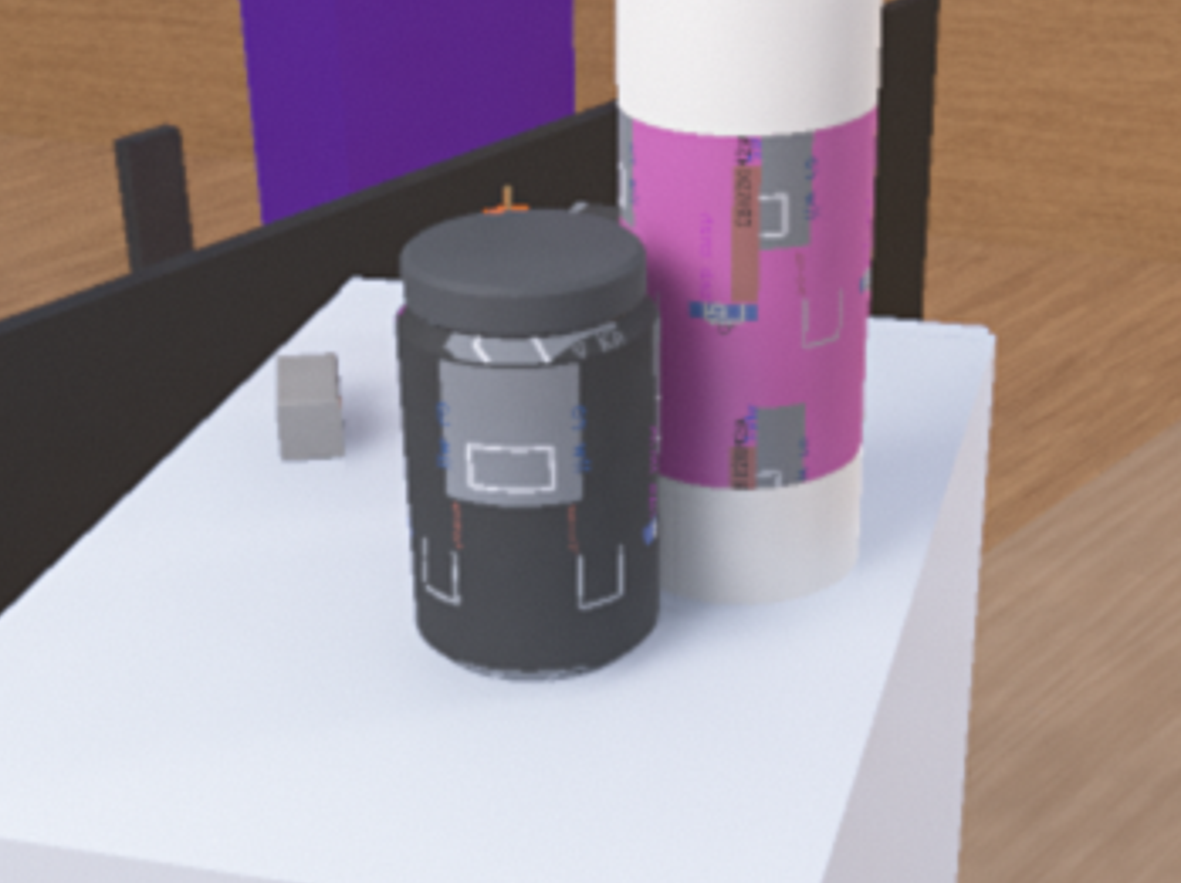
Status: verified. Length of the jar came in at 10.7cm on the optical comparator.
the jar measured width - 5.7cm
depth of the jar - 47.9cm
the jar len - 10.7cm
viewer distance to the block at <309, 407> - 61.6cm
